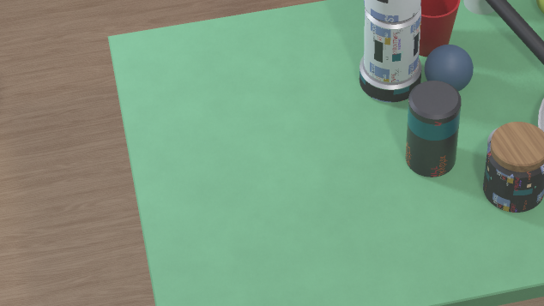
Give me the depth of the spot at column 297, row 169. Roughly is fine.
~1.8 m
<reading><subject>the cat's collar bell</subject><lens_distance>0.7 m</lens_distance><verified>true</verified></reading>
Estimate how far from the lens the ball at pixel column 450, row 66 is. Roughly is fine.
~1.8 m
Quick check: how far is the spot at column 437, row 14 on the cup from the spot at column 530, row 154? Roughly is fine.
~0.3 m
